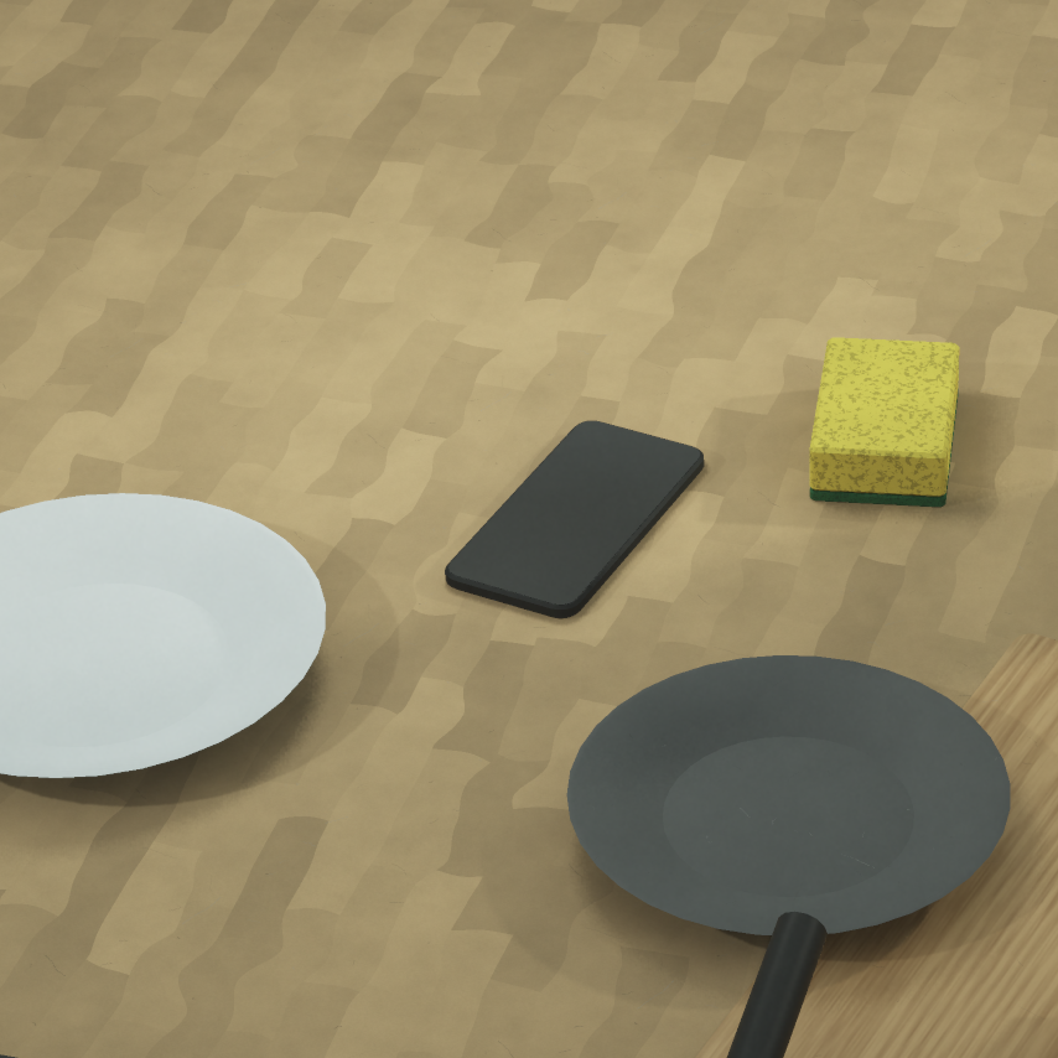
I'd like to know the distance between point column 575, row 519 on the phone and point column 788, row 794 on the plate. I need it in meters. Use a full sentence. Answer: The Euclidean distance from point column 575, row 519 on the phone to point column 788, row 794 on the plate measures 0.24 m.
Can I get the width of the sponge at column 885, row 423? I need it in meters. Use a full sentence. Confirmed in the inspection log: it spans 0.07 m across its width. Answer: The span of the sponge at column 885, row 423 from edge to edge is 0.07 m.
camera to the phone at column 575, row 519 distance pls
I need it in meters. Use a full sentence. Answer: The phone at column 575, row 519 sits 2.02 m from the camera.
